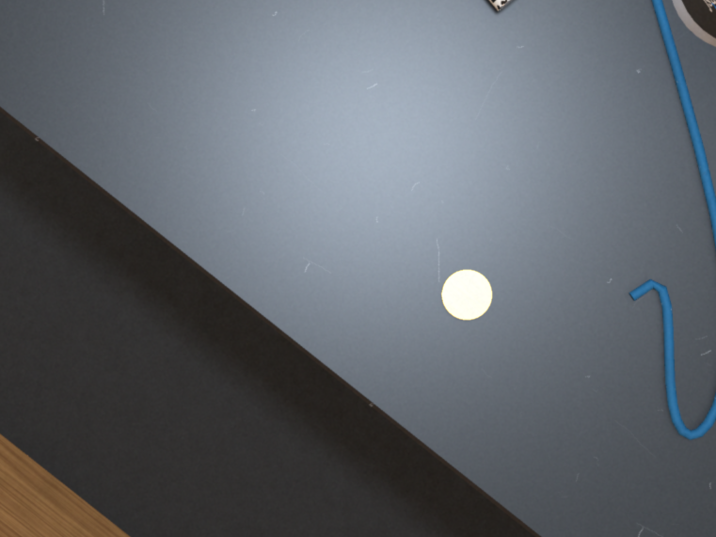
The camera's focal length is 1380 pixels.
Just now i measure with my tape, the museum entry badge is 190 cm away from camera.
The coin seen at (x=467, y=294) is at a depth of 64.1 cm.
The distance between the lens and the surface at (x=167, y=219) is 64.1 cm.
